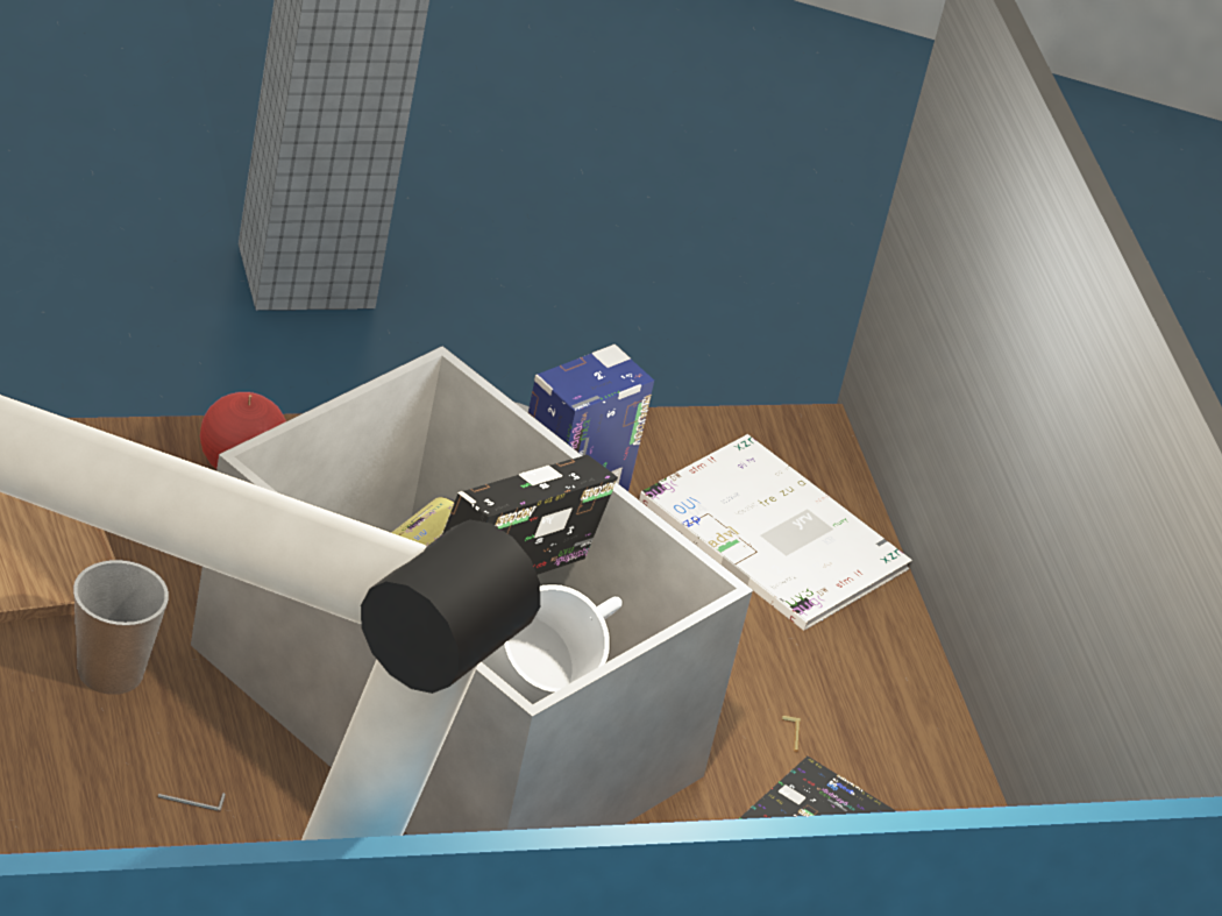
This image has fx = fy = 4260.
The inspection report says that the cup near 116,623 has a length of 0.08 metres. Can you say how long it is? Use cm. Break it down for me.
True span ≈ 8.0 cm (your figure)
No estimate is needed, so the answer is 8.0 cm.
